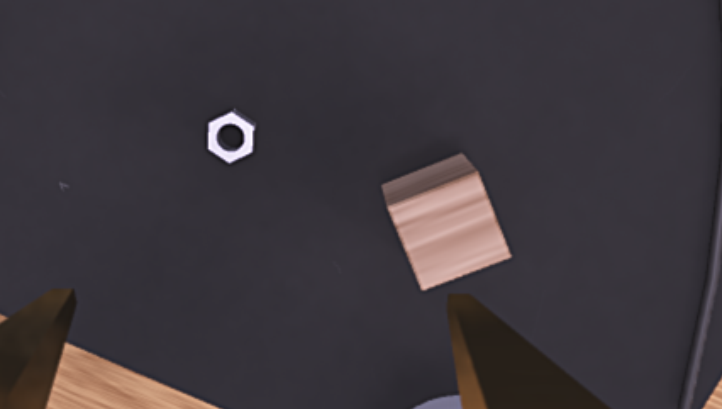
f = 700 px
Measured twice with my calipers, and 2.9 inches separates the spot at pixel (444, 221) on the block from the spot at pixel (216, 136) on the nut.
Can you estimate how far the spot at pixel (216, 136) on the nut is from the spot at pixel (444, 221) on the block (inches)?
2.9 inches
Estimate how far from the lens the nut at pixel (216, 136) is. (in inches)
8.4 inches from the camera.
